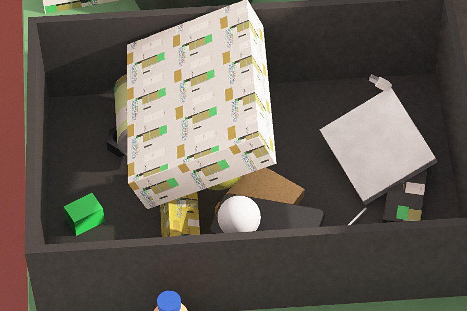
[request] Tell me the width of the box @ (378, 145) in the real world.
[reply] Probably around 12 centimetres.
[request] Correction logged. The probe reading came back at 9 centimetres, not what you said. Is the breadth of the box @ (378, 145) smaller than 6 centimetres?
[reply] Nope.
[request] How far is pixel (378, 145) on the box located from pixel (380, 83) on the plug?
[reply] 7 centimetres
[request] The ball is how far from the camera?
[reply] That's 166 centimetres.
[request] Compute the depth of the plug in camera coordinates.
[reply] The camera is 180 centimetres from the plug.
